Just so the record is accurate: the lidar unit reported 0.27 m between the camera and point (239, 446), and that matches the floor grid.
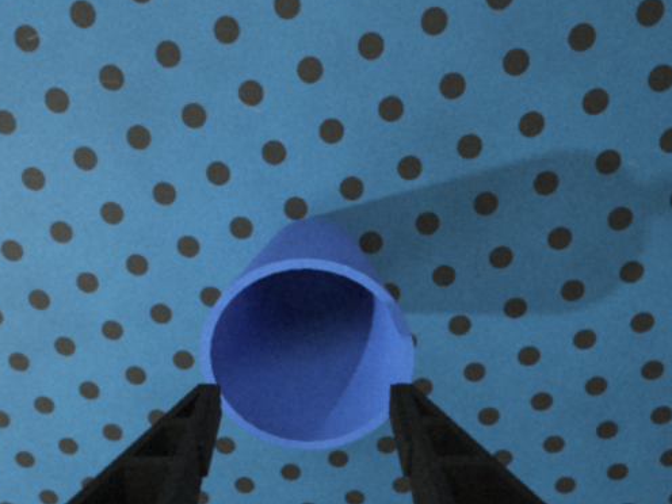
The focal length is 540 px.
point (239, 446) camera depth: 0.27 m.
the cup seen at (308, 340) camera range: 0.22 m.
